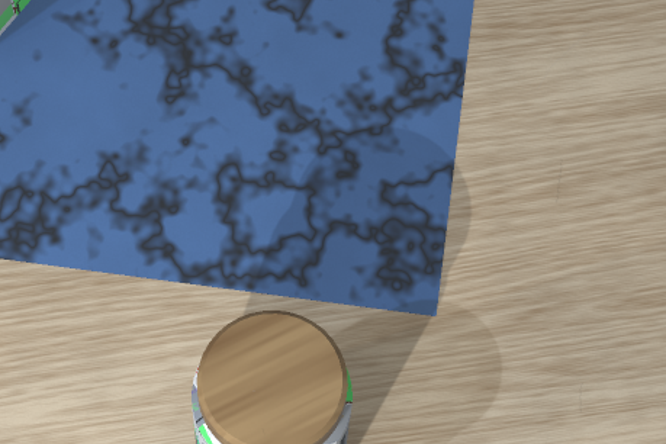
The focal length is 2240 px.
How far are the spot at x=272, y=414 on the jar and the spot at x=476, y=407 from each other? About 0.134m
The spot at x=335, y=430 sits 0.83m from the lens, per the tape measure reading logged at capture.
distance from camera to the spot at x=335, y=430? 0.83m
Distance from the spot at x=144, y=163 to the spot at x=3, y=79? About 0.072m
